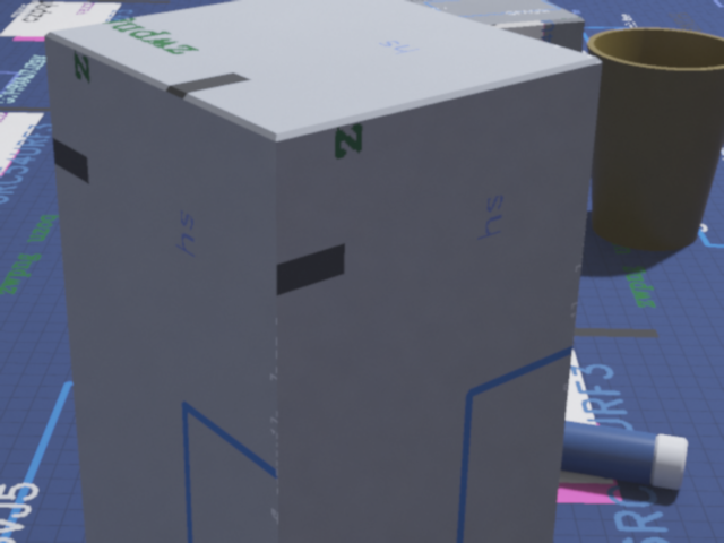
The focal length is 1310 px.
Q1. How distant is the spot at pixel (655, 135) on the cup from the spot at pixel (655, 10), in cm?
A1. 52.1 centimeters

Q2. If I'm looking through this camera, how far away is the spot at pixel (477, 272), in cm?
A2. 22.1 centimeters

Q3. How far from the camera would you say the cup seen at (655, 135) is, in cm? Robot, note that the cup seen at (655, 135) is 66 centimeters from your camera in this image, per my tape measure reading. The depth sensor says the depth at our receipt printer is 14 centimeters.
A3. 66 centimeters

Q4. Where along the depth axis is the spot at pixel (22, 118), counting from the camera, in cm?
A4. 87 centimeters

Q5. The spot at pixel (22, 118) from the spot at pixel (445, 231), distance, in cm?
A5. 69.3 centimeters

